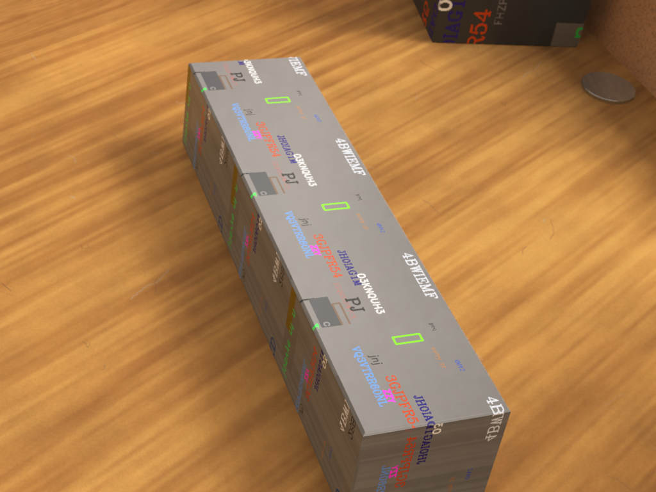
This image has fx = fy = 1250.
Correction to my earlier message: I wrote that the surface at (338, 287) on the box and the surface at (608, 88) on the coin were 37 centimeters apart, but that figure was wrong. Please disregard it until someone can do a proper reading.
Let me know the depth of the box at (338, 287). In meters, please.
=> 0.388 metres
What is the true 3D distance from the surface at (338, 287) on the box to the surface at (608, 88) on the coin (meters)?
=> 0.248 metres
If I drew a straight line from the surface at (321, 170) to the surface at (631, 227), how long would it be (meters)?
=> 0.142 metres
